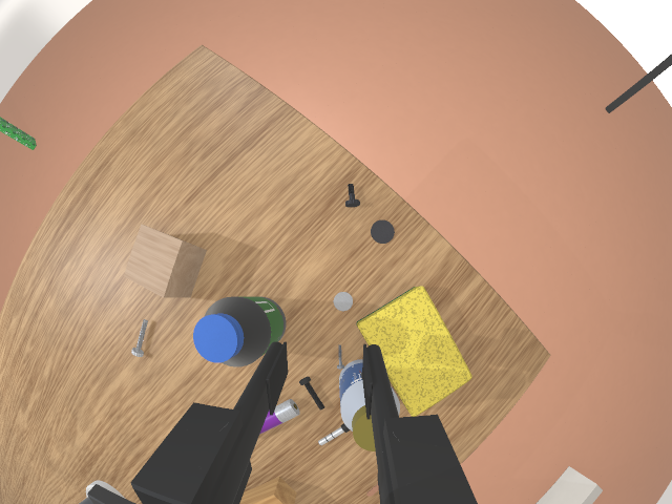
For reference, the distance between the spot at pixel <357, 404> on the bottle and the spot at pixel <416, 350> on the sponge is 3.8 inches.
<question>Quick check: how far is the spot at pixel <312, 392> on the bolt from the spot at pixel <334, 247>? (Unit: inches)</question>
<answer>5.8</answer>
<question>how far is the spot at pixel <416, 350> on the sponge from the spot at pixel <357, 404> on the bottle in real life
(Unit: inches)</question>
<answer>3.8</answer>
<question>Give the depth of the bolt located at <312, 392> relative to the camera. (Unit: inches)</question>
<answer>10.4</answer>
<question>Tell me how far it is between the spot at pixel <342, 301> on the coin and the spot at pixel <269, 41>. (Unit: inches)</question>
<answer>71.7</answer>
